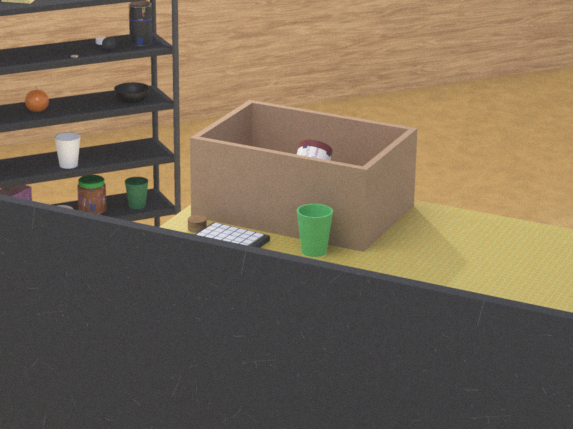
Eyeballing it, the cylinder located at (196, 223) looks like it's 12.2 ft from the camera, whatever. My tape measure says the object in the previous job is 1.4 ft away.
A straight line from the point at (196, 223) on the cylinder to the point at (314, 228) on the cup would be 0.9 ft long.
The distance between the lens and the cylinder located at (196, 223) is 10.7 ft.
